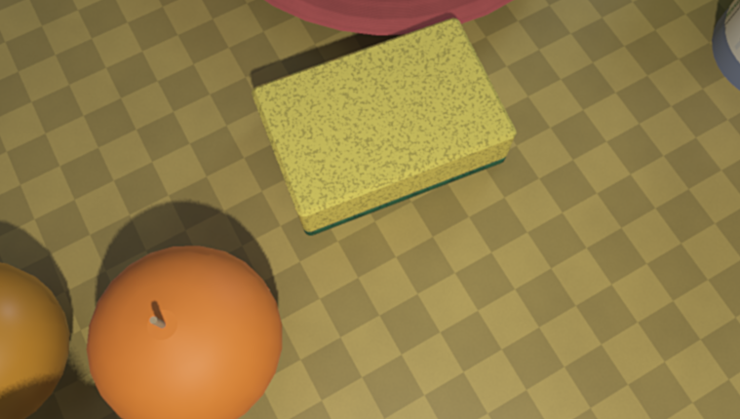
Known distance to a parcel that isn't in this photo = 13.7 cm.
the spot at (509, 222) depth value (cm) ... 32.8
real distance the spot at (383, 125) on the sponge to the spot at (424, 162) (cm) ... 2.6
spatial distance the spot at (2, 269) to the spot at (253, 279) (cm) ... 10.1
